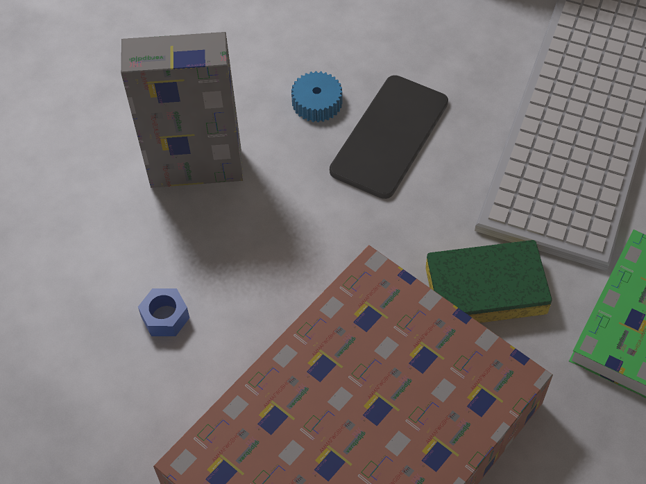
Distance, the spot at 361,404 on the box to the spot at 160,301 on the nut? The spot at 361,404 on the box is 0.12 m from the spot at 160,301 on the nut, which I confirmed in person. 0.12 m
